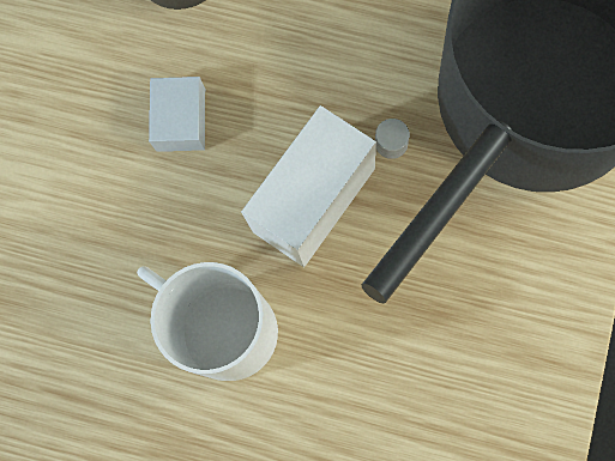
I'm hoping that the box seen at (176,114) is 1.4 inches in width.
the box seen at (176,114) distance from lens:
27.6 inches.
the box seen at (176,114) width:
1.9 inches.
